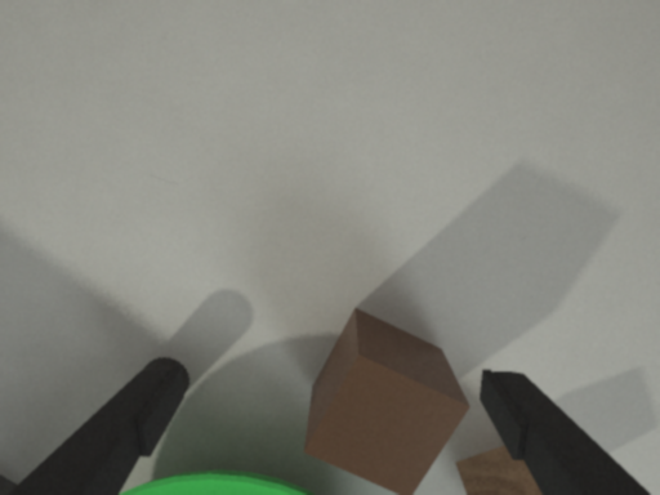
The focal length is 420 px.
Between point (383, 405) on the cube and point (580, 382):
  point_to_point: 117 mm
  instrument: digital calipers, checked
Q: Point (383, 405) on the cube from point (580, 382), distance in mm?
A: 117 mm
